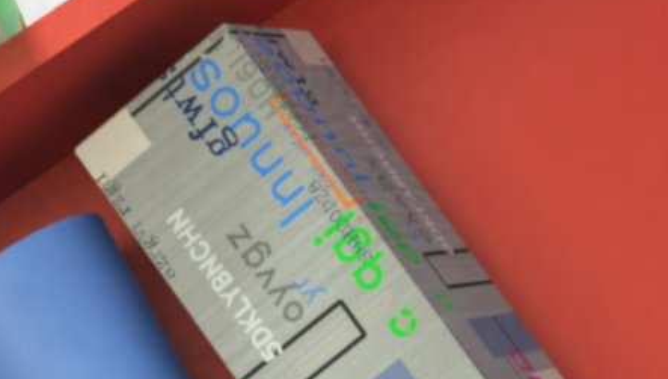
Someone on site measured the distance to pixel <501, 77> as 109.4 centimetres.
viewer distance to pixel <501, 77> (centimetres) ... 109.4
